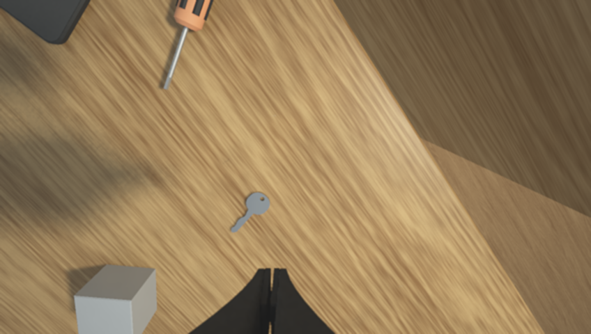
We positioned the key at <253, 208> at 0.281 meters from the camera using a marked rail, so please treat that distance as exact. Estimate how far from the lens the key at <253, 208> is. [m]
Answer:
0.281 meters
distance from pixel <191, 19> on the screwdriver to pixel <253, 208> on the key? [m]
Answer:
0.159 meters
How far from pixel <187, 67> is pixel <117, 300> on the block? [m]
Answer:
0.2 meters
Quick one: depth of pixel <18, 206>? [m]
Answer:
0.286 meters
